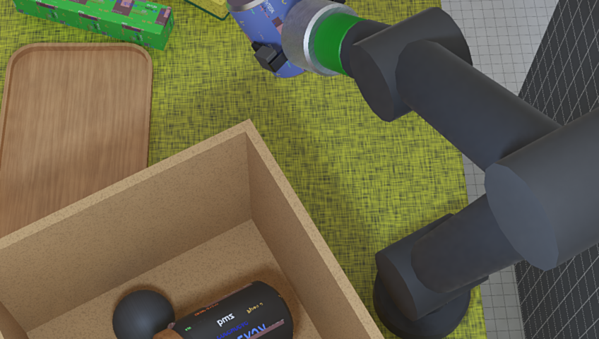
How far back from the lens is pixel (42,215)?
1155 millimetres
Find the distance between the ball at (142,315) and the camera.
1037 millimetres
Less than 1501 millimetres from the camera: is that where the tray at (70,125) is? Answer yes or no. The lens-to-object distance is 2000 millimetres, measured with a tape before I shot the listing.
no
